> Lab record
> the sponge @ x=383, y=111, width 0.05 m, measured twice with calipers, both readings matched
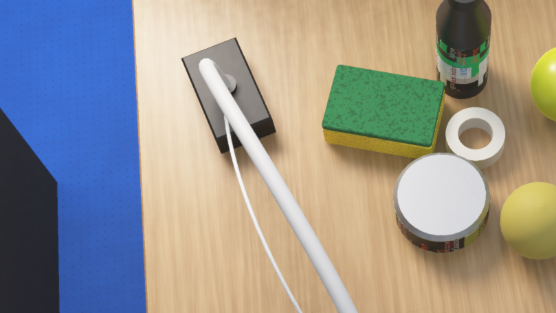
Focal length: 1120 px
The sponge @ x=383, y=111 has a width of 0.05 m.
